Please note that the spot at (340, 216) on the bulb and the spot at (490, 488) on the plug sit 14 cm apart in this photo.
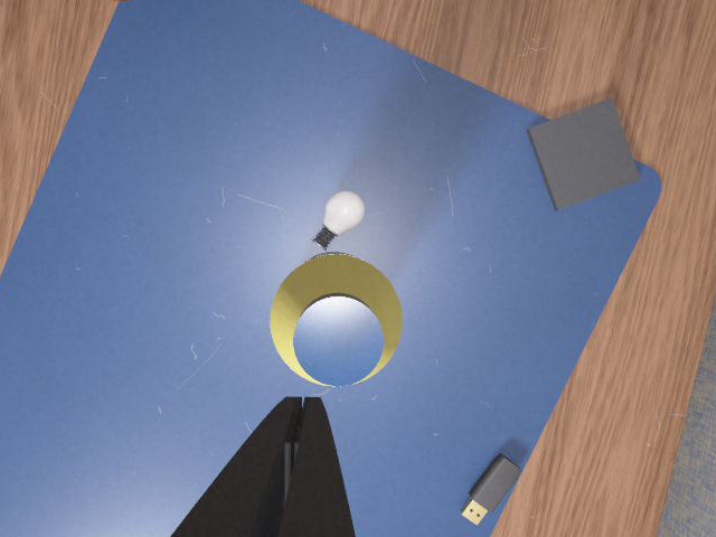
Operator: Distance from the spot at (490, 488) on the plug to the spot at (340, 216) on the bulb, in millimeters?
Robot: The straight-line distance between the spot at (340, 216) on the bulb and the spot at (490, 488) on the plug is 140 mm.
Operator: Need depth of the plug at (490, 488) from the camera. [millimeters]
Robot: The z-distance from the camera to the plug at (490, 488) is 225 mm.
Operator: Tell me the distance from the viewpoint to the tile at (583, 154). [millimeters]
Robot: The camera sees the tile at (583, 154) at a depth of 223 mm.
